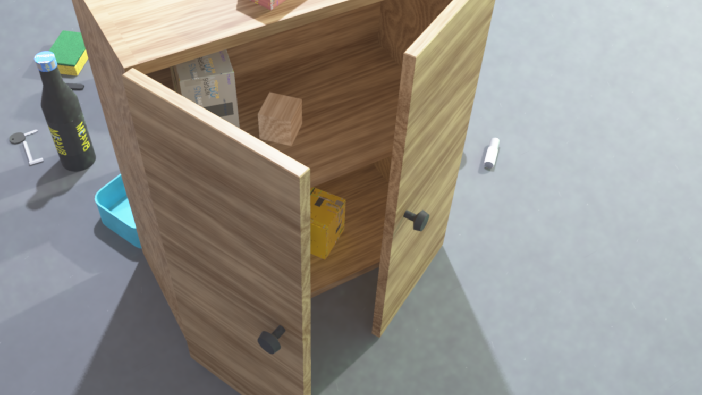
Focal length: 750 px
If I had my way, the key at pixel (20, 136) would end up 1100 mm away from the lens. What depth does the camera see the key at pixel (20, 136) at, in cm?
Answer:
137.3 centimeters
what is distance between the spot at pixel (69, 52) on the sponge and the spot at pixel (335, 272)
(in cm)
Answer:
74.4 centimeters
